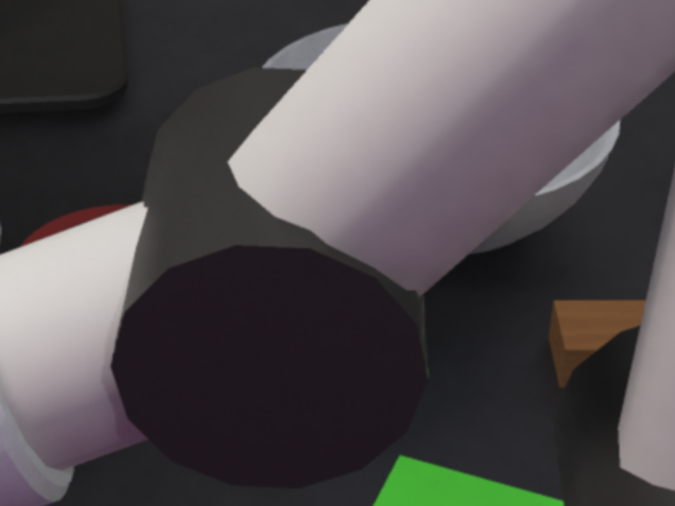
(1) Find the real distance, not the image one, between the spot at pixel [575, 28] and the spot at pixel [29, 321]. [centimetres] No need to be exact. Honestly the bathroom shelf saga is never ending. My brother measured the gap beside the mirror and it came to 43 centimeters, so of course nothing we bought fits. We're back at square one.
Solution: It comes to 16 centimeters.
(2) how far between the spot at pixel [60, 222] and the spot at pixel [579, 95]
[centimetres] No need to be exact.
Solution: 47 centimeters or so.
